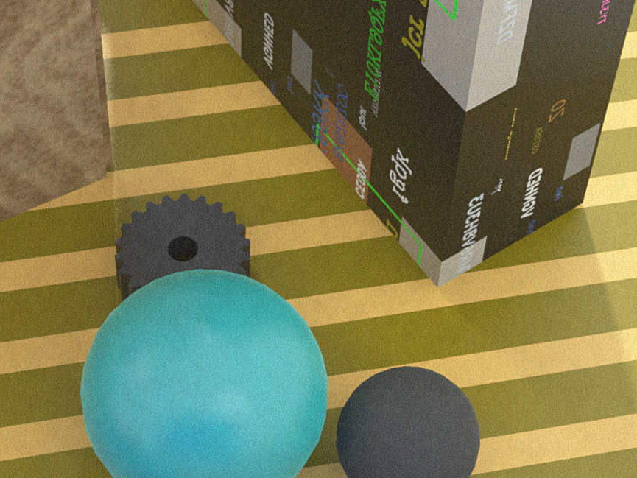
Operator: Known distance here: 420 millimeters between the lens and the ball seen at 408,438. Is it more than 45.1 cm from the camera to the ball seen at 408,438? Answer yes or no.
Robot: No.
